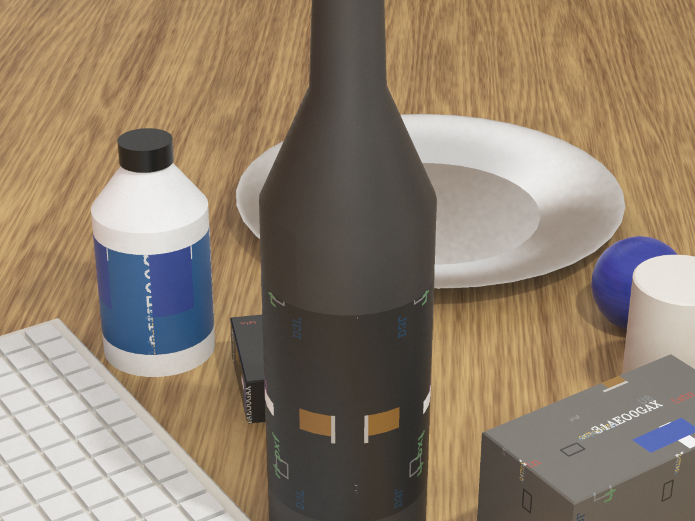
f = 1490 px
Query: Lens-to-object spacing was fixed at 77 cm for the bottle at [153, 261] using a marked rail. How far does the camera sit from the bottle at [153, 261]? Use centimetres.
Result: 77
